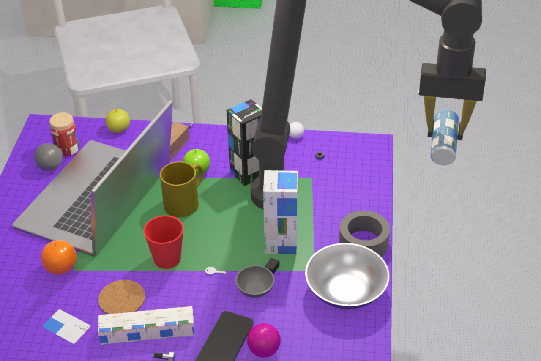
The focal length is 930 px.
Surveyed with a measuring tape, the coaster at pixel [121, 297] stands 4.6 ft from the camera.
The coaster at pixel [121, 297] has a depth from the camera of 4.6 ft.
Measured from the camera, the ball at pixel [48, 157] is 5.2 ft away.
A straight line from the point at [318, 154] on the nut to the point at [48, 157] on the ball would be 1.5 ft long.
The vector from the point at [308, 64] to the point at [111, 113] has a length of 3.9 ft.
